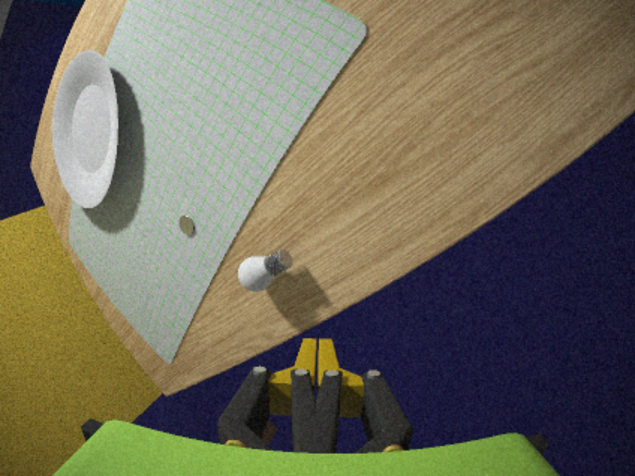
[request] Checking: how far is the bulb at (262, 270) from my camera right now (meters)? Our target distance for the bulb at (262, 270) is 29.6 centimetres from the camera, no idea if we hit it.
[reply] 0.241 m
